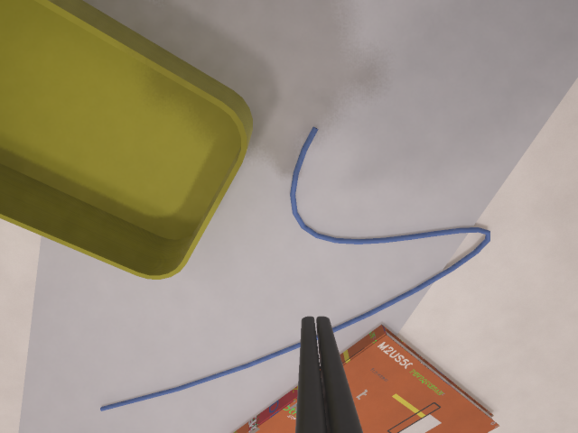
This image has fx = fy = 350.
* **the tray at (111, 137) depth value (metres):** 0.2
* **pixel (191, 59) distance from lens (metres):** 0.187
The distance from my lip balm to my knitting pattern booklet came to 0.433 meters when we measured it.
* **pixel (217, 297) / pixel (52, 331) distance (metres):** 0.128
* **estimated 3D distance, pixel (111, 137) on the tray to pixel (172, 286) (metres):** 0.108
